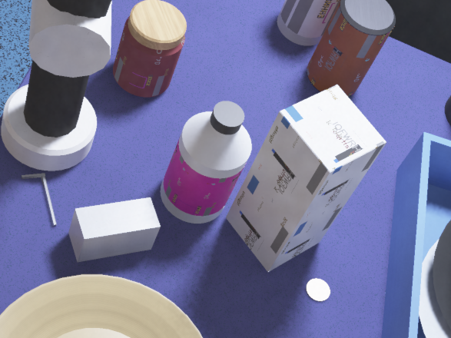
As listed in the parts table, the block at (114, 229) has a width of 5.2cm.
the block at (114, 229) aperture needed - 5.2cm.
